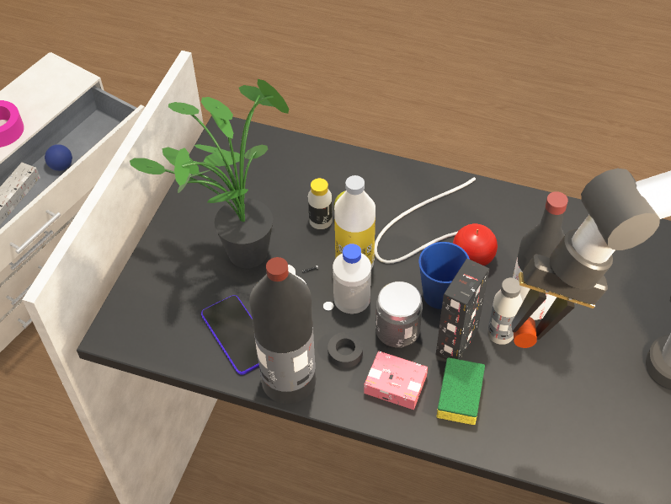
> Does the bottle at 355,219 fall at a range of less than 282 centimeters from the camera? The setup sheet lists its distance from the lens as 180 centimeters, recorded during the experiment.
yes
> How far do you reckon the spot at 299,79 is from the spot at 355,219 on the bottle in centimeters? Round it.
212
